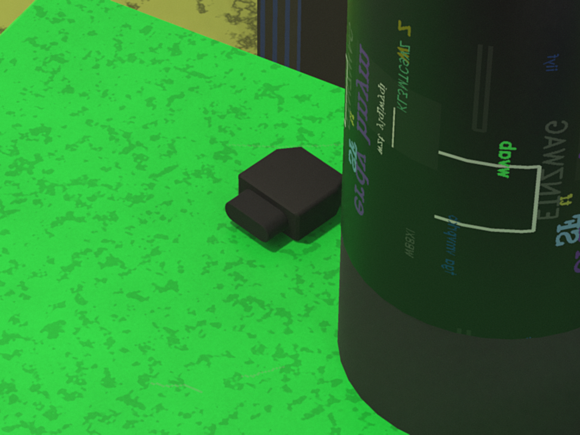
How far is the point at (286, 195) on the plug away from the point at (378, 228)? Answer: 85mm
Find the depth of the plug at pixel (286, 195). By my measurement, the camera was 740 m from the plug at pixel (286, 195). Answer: That 740 m doesn't fit this picture. I'd estimate 736mm.
